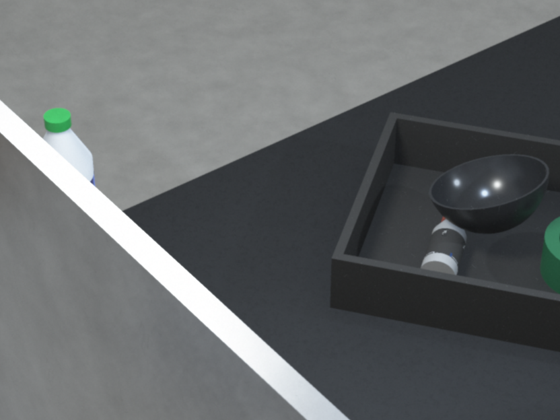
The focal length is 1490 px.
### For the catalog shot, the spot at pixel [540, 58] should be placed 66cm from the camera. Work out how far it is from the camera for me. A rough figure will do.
214cm

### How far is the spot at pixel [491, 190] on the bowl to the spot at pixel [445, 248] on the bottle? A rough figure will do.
13cm

